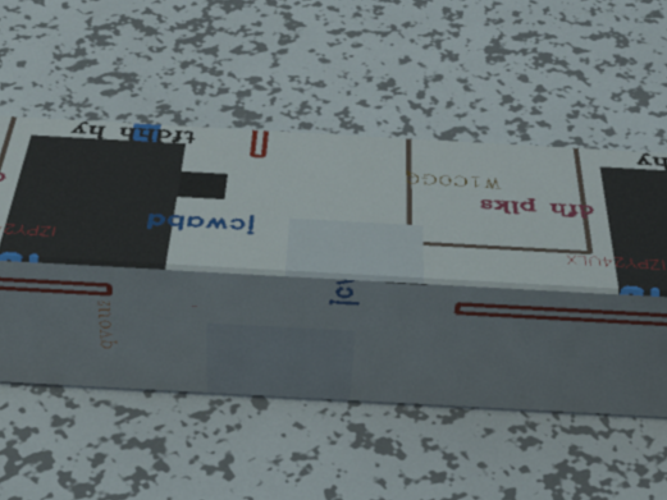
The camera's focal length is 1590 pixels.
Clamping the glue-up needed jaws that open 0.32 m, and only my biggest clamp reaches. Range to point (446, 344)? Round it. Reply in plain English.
That's 0.31 m.
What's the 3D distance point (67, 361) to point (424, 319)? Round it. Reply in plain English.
Looks like 0.07 m.
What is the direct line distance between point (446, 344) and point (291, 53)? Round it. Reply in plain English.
Around 0.13 m.
